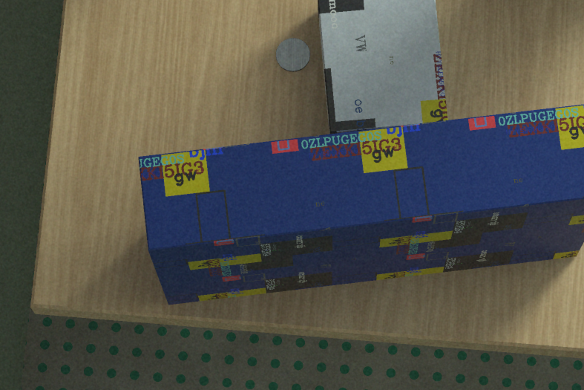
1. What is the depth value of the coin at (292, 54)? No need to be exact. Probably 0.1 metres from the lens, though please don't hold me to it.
Along the camera's viewing axis, the coin at (292, 54) is 1.6 metres out.
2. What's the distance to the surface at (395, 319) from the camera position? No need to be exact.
The z-distance from the camera to the surface at (395, 319) is 1.6 metres.
